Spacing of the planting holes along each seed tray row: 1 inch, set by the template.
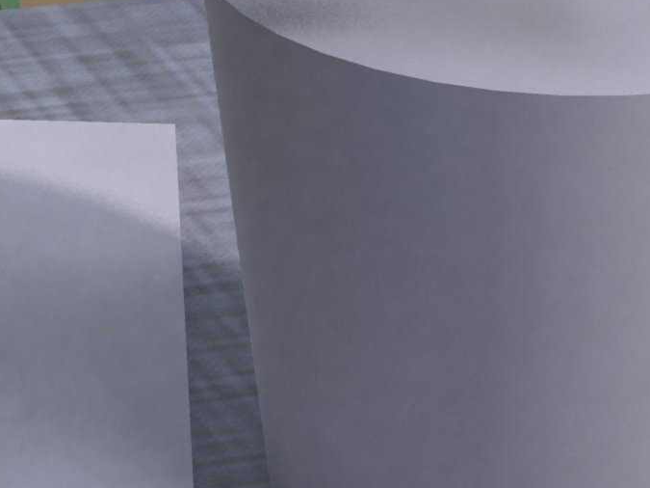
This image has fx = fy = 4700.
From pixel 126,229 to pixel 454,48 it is 7.4 inches.
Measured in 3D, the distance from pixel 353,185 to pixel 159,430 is 4.2 inches.
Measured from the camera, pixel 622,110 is 29.2 inches away.
